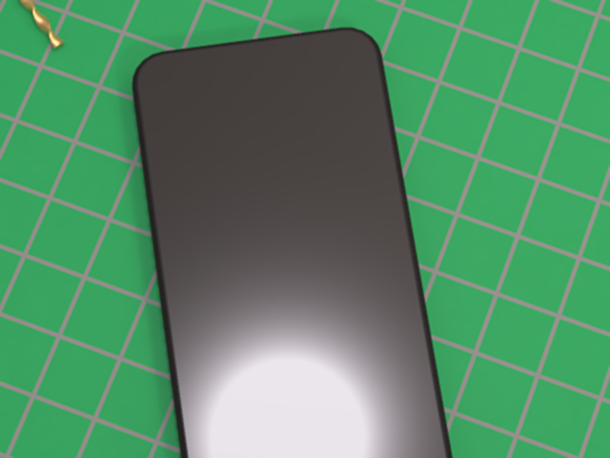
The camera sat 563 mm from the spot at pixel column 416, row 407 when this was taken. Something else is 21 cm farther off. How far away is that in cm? Going by the figure you gave, it's 77.3 cm.
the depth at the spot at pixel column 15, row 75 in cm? Depth: 60.2 cm.
